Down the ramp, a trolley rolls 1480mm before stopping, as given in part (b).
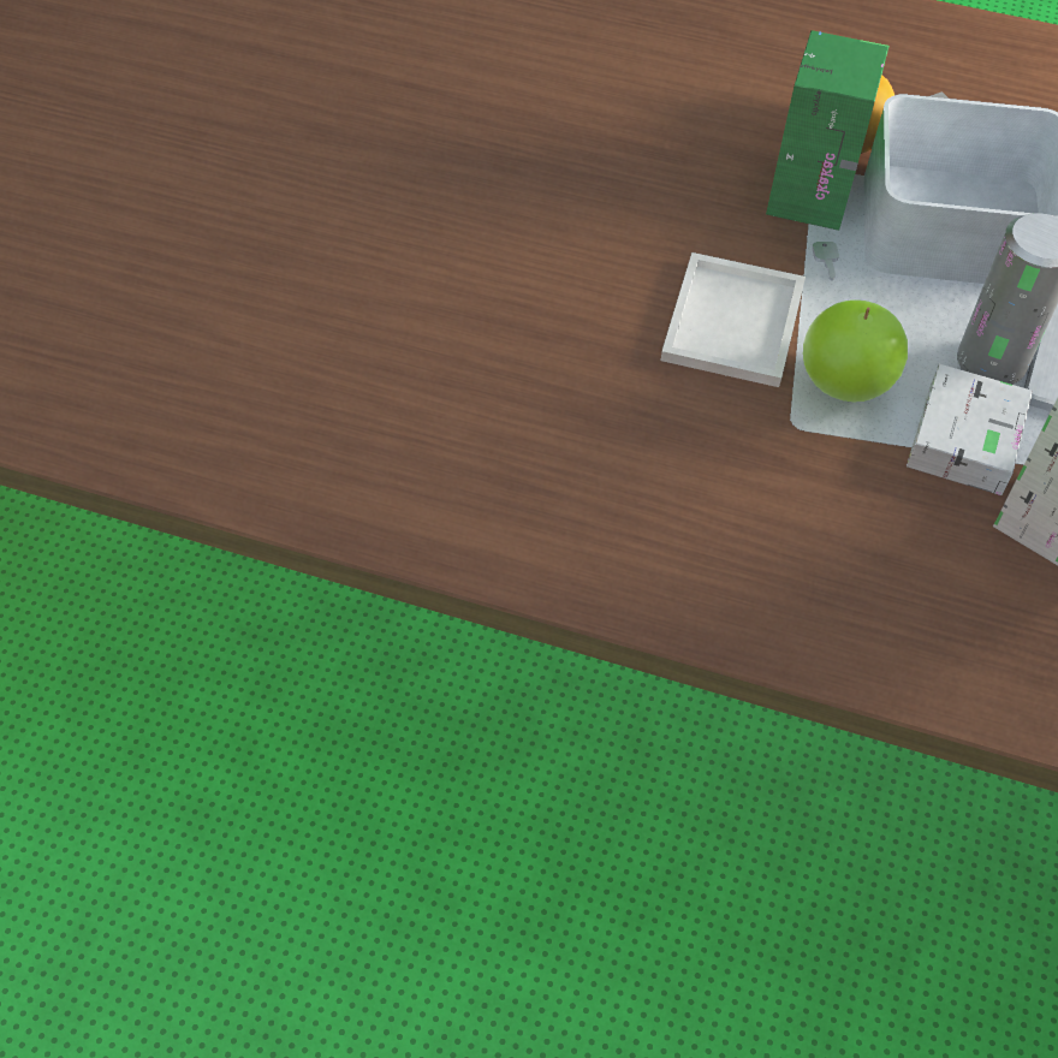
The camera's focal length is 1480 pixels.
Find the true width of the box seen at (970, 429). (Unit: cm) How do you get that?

Depth ≈ 106.2 cm
Edge pixels: (921, 414), (1019, 443)
Size in the image = √((1019 − 921)² + (443 − 414)²) = 102 px
Actual size = depth × size in the image ÷ focal length = 106.2 × 102 ÷ 1480 = 7.3 cm
